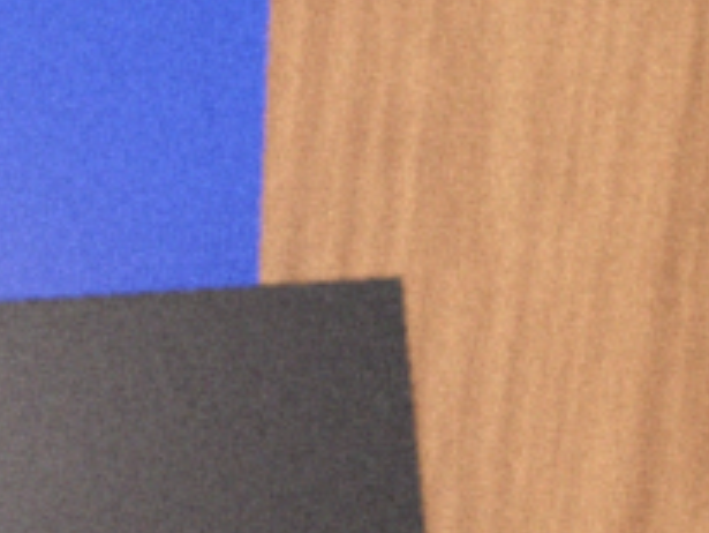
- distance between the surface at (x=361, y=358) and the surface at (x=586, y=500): 5 in.
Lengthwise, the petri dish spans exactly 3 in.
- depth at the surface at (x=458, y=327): 18 in.
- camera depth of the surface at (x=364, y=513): 14 in.
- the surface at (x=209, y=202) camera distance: 16 in.
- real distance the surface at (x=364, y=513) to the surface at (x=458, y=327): 4 in.
